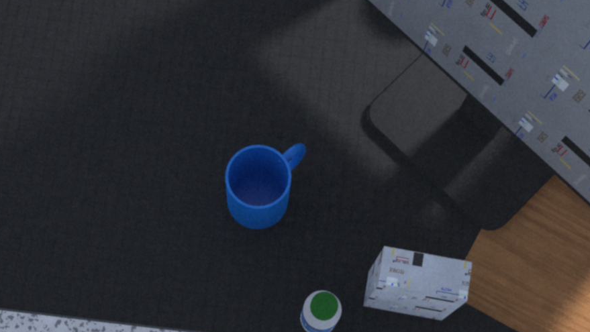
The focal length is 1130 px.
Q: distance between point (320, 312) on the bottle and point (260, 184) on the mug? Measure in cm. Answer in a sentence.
From point (320, 312) on the bottle to point (260, 184) on the mug it is 21 cm.
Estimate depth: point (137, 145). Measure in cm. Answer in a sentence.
The camera sees point (137, 145) at a depth of 138.7 cm.
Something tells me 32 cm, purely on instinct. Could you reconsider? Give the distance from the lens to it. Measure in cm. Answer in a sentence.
Seen from the camera, point (137, 145) lies at a depth of 138.7 cm.
